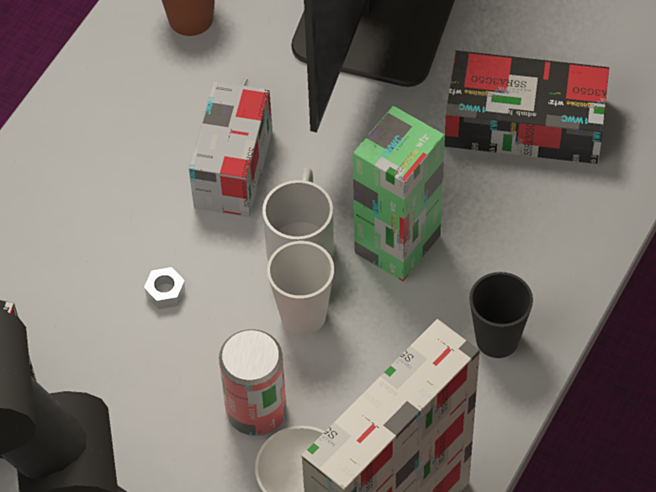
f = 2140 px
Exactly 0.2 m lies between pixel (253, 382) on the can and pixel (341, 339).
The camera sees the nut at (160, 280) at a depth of 2.5 m.
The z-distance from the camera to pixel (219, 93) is 2.6 m.
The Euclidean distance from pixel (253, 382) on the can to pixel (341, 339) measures 0.2 m.
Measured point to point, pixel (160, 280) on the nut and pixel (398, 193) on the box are 0.3 m apart.
